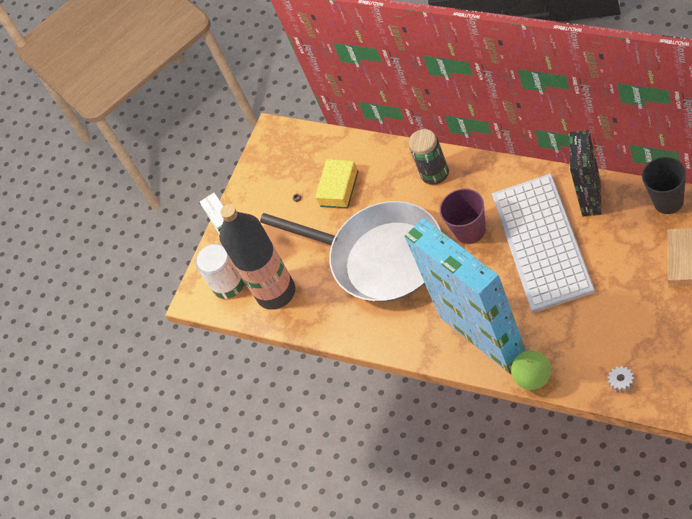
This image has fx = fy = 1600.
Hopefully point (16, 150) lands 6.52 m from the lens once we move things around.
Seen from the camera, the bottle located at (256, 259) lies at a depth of 3.16 m.
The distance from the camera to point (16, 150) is 4.9 m.
